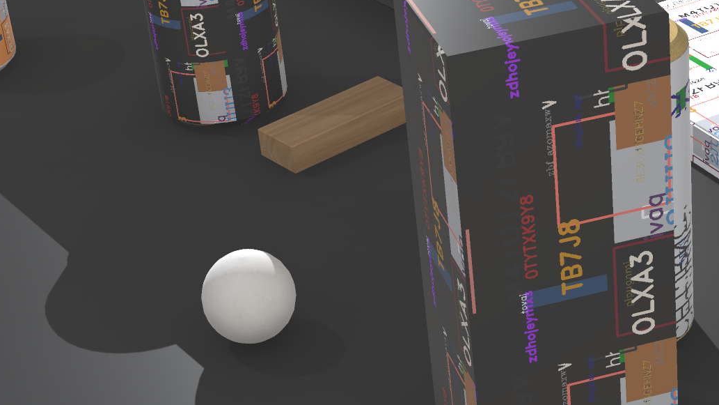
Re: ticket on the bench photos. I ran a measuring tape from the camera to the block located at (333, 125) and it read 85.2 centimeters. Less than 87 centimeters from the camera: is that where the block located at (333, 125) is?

Yes

